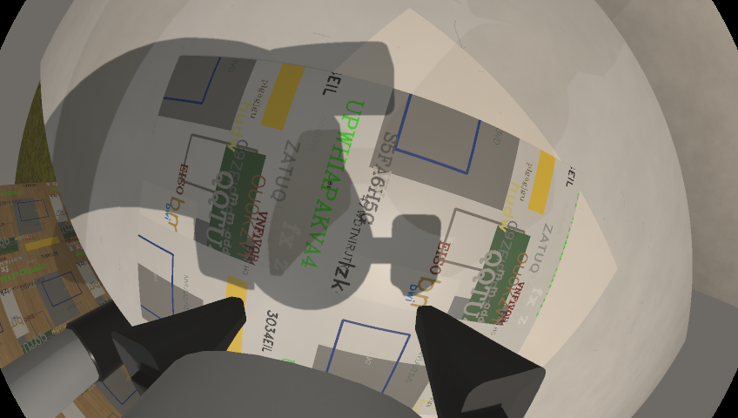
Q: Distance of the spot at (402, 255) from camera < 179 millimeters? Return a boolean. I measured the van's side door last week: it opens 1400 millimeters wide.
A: True.
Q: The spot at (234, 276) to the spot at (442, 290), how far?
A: 124 millimeters.
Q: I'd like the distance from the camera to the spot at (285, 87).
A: 122 millimeters.
